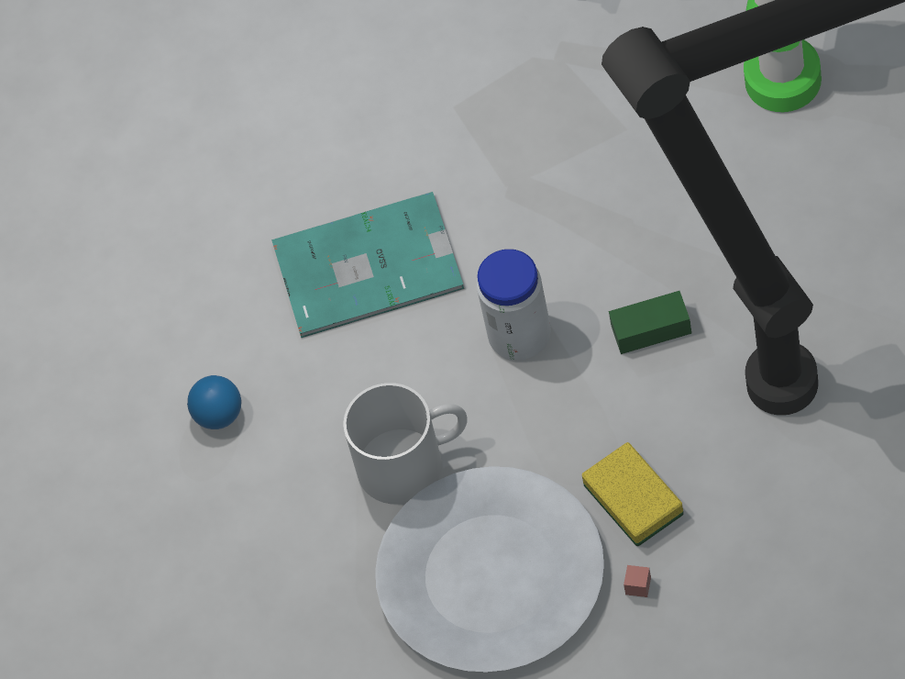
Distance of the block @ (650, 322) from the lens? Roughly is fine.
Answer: 440cm
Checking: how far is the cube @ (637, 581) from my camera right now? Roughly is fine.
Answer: 425cm
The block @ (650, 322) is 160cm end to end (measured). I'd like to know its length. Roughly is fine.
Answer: Roughly 8cm. The 160cm figure must have the wrong number or unit.
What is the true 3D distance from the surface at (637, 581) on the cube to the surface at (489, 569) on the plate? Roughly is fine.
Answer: 16cm
